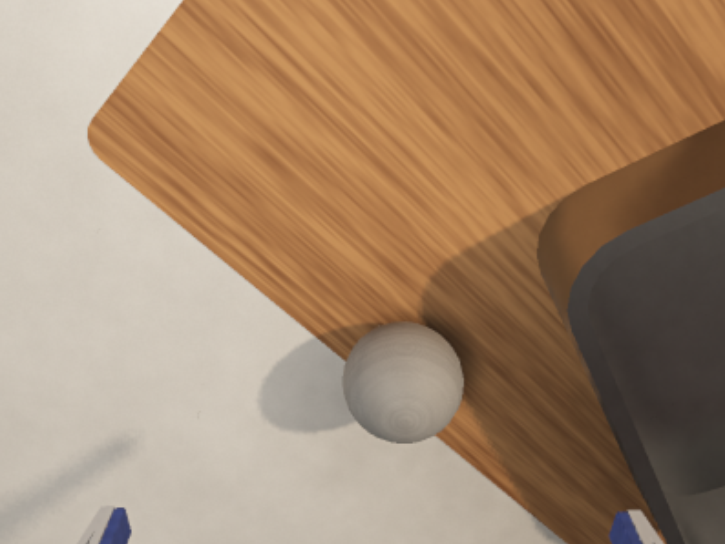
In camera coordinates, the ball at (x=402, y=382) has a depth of 19.3cm.
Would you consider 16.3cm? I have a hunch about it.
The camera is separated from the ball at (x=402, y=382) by 19.3cm.
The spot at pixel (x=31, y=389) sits 24.6cm from the camera.
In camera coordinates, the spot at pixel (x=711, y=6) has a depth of 17.8cm.
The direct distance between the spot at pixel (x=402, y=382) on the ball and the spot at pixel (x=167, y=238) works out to 9.8cm.
